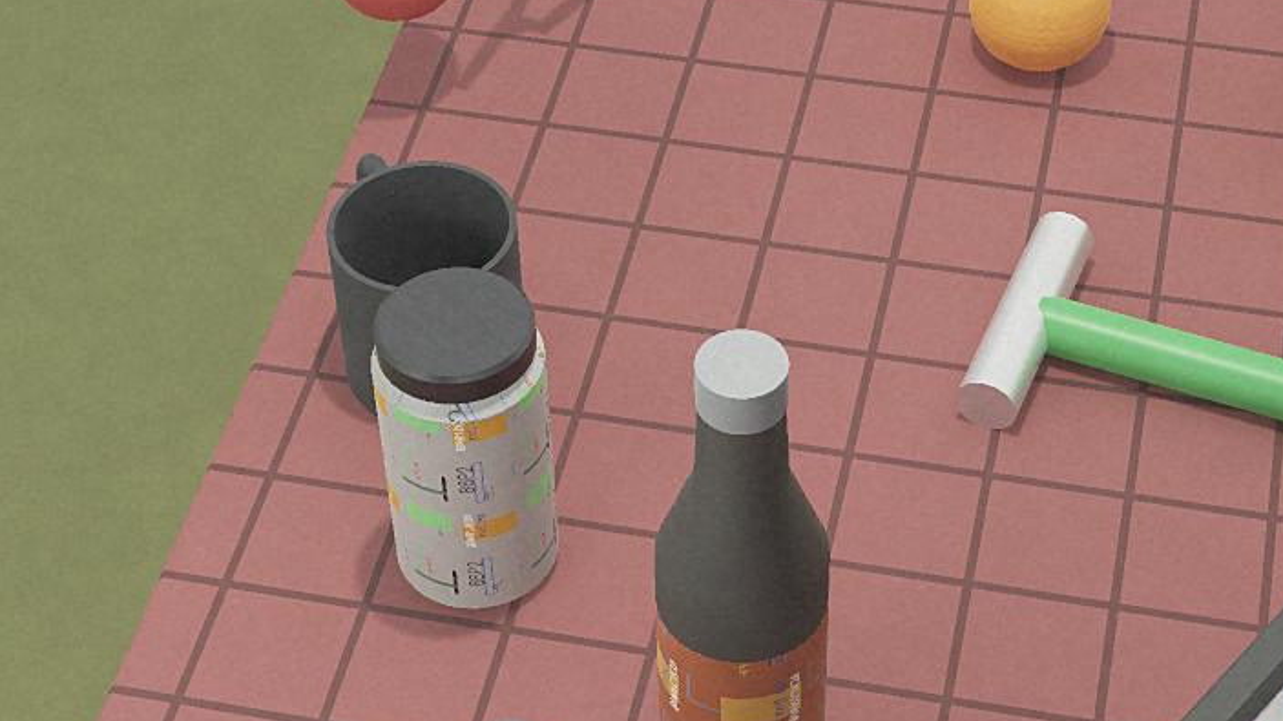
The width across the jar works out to 64 millimetres.
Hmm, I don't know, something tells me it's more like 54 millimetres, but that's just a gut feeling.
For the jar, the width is 64 millimetres.
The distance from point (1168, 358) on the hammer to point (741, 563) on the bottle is 316 millimetres.
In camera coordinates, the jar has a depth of 1032 millimetres.
